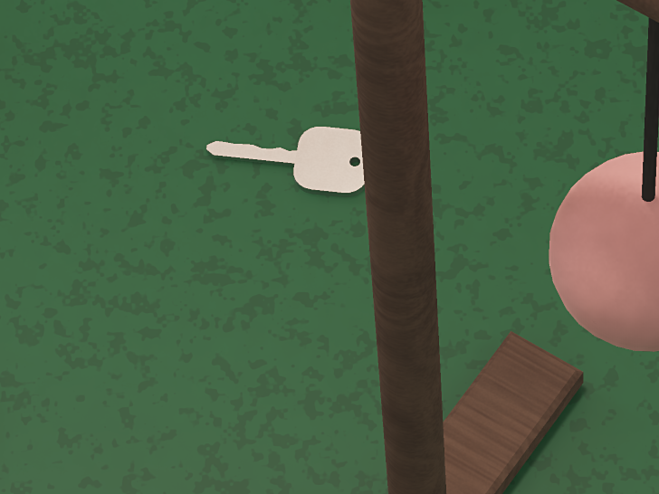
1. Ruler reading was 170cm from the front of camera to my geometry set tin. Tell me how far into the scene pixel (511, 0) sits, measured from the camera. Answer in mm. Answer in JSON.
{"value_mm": 1451}
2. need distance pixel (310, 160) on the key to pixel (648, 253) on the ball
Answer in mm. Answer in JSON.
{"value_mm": 378}
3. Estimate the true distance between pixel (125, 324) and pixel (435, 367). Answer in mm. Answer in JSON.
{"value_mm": 194}
